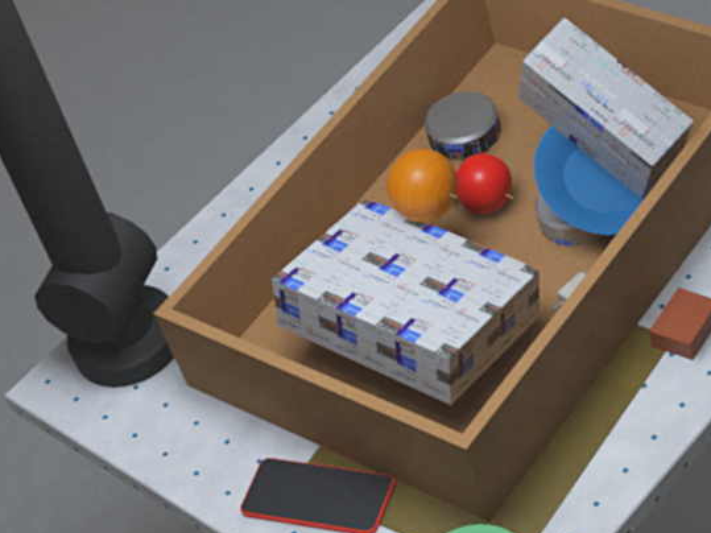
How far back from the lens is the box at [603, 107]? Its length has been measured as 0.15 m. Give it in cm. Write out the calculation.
Actual size = 15.0 cm, as given
Opposite edges: (532, 51), (671, 163)
Size in the image = √((671 − 532)² + (163 − 51)²) = 179 px
Focal length ≈ 2100 px
Depth = focal length × actual size ÷ size in the image = 2100 × 15.0 ÷ 179 = 176.0 cm
